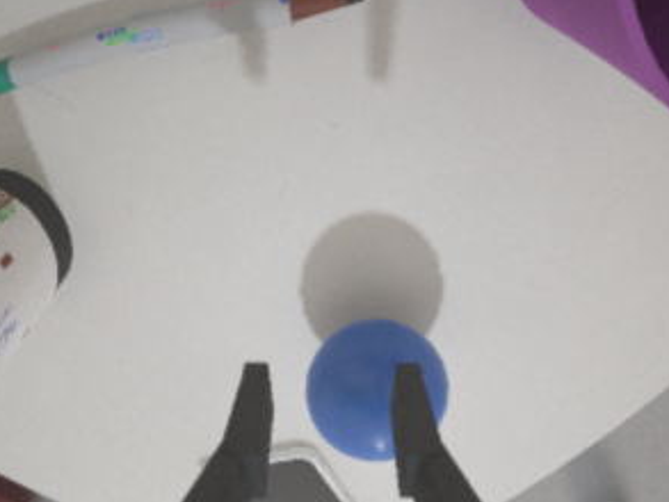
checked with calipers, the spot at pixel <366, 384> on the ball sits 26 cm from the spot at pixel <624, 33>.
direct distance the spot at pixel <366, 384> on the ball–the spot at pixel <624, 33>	26 cm
